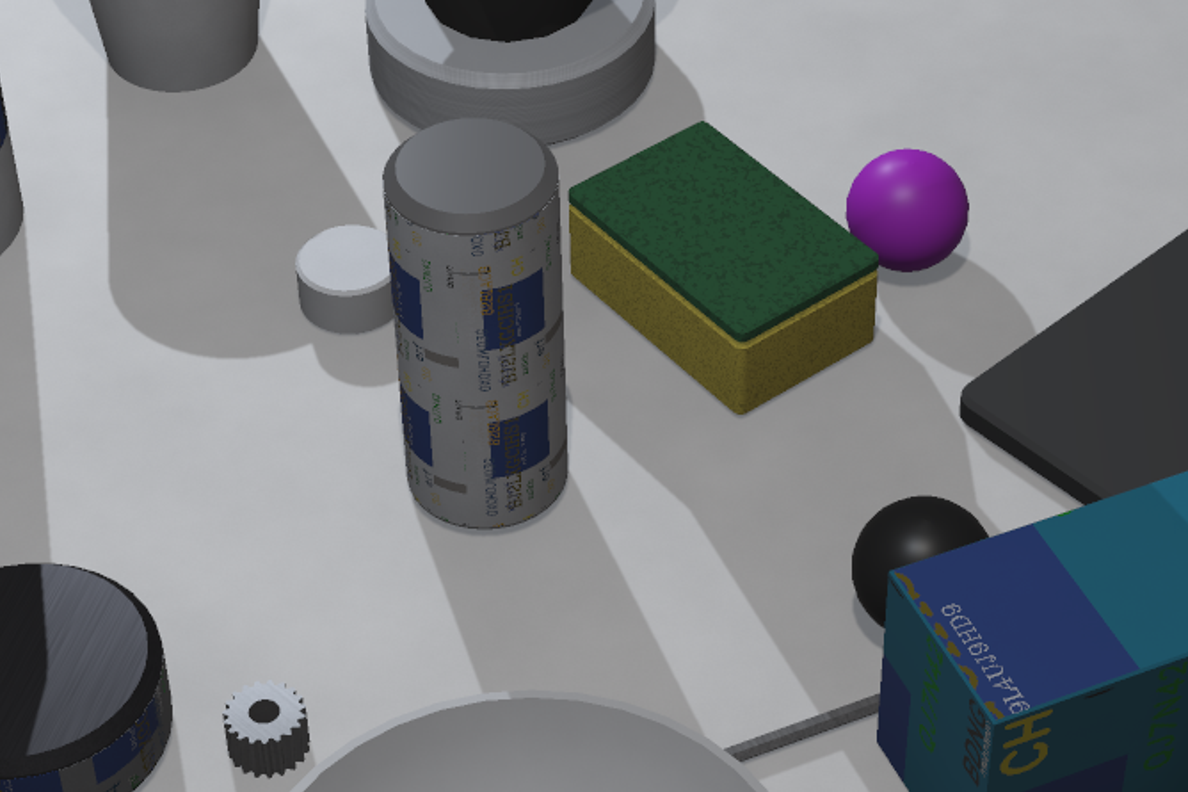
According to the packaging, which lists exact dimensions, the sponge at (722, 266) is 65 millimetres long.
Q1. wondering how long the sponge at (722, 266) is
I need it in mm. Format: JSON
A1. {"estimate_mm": 65}

